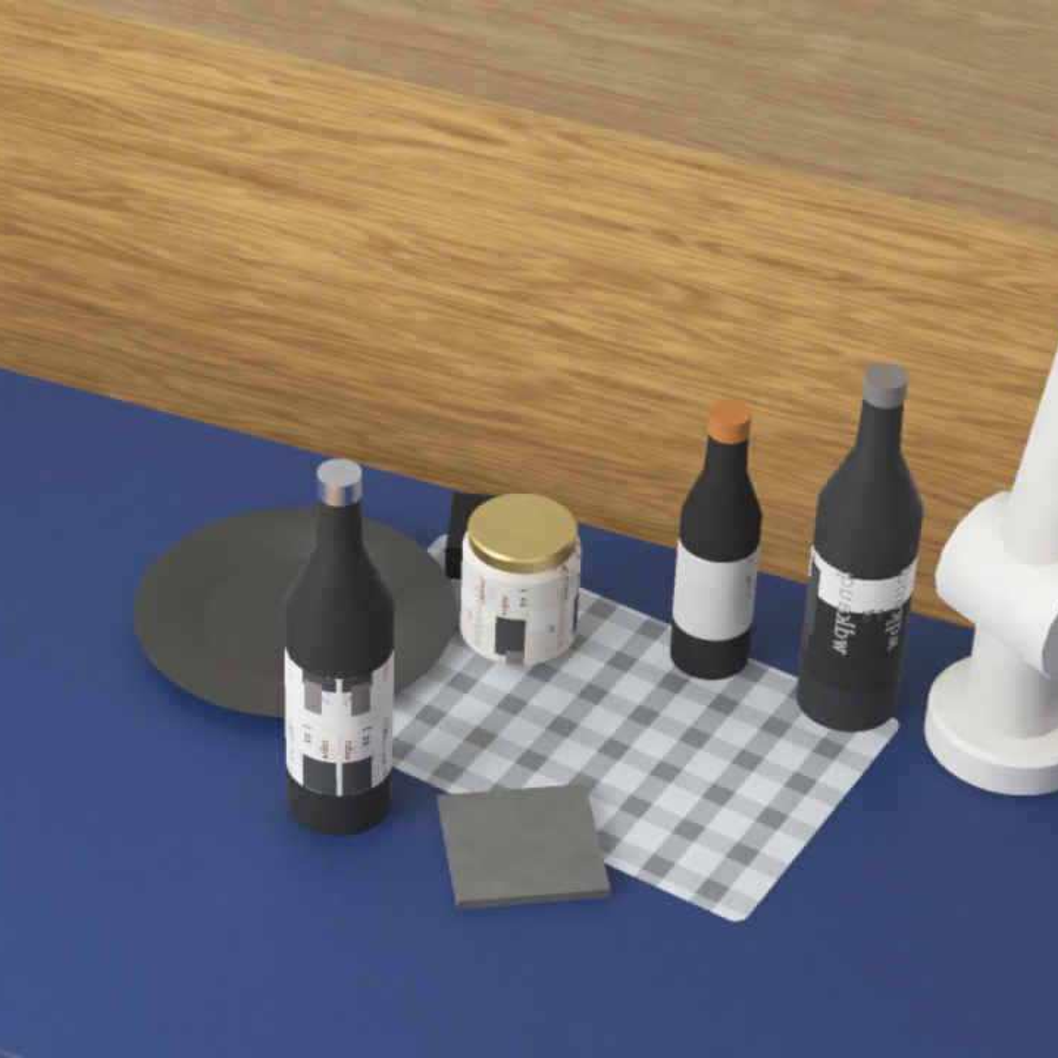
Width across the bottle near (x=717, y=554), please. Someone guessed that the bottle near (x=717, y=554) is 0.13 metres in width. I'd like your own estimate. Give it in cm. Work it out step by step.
Depth ~ 251.6 cm
Edges: (678, 536), (759, 543)
Apparent span = sqrt((759 - 678)**2 + (543 - 536)**2) = 81 px
Focal length ~ 3430 px
Real span = depth * apparent span / focal length = 251.6 * 81 / 3430 = 5.9 cm
